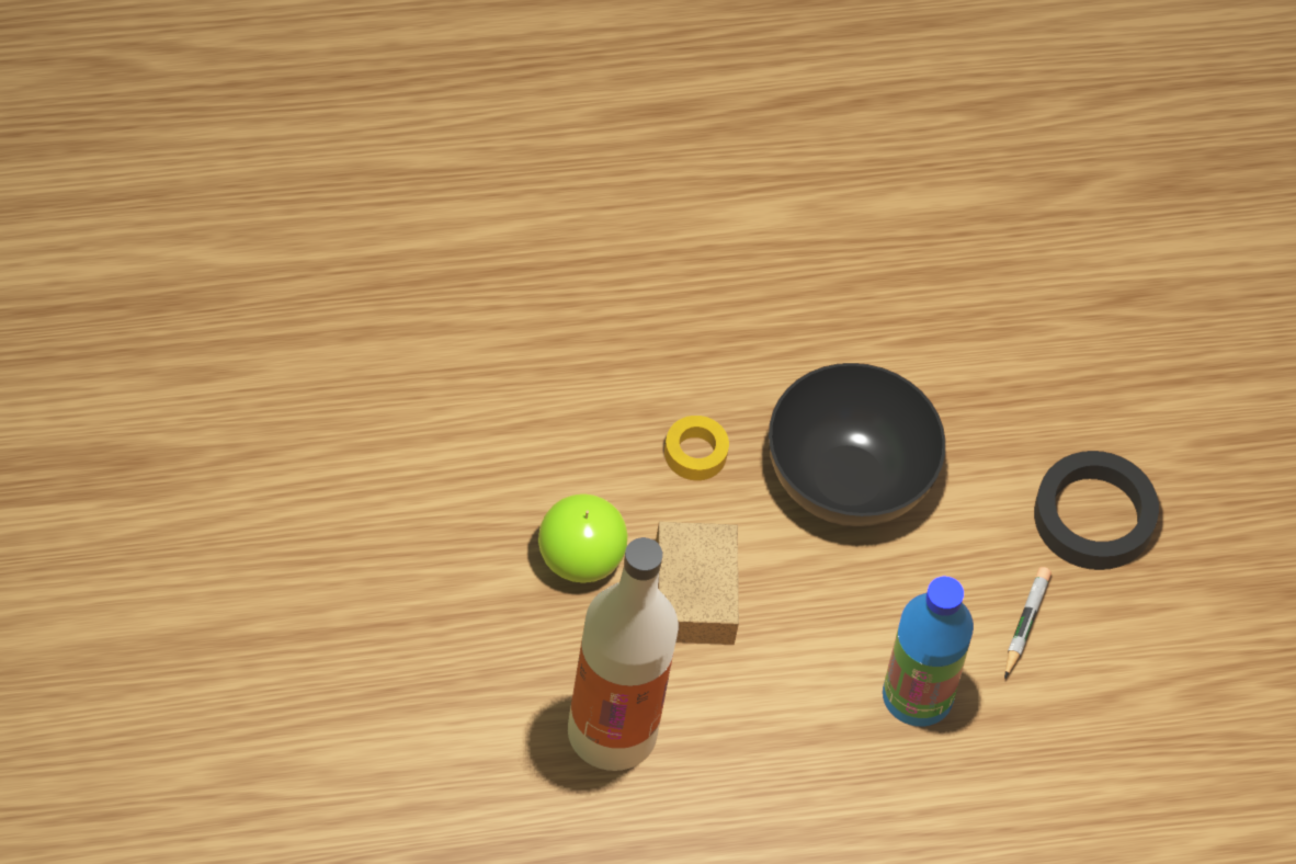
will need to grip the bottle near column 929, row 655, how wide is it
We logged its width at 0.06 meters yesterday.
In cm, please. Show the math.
True size ≈ 6.0 cm (from the question)
No estimate is needed, so the answer is 6.0 cm.
